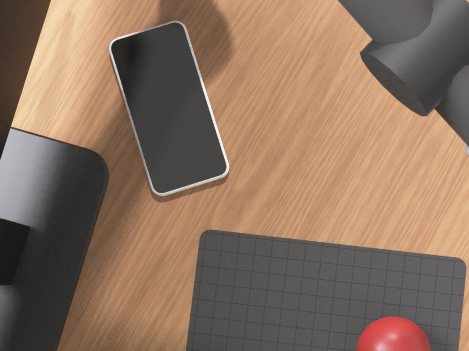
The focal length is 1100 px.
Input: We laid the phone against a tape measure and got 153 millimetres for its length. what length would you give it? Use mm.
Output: 153 millimetres.
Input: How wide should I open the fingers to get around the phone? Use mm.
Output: 74 millimetres.
